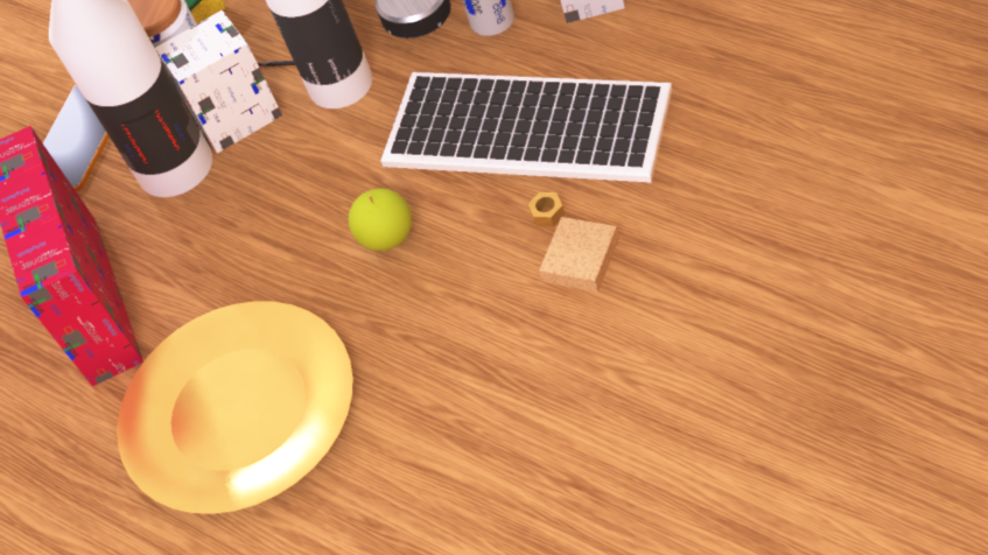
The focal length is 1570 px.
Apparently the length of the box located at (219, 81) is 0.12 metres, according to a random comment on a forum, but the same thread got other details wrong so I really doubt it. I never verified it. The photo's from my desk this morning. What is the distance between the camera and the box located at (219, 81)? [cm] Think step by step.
True size ≈ 13.5 cm
Endpoints: (191, 28), (249, 133)
Size in the image = sqrt((249 - 191)^2 + (133 - 28)^2) = 120 px
Depth = focal length * true size / size in the image = 1570 * 13.5 / 120 = 176.6 cm
